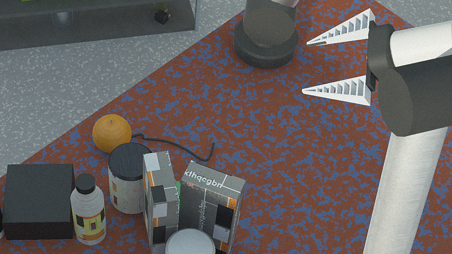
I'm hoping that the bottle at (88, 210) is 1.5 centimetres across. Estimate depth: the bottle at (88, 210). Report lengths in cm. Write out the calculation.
True size ≈ 4.9 cm
Opposite edges: (72, 211), (104, 206)
Apparent size = sqrt((104 - 72)^2 + (211 - 206)^2) = 32 px
Focal length ≈ 790 px
Depth = focal length * true size / apparent size = 790 * 4.9 / 32 = 121.0 cm
